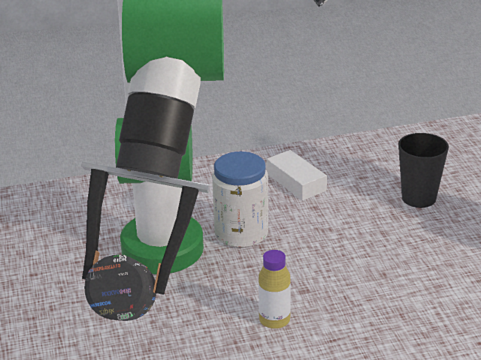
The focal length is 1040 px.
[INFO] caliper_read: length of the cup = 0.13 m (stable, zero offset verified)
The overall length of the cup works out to 0.13 m.
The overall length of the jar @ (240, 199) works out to 0.16 m.
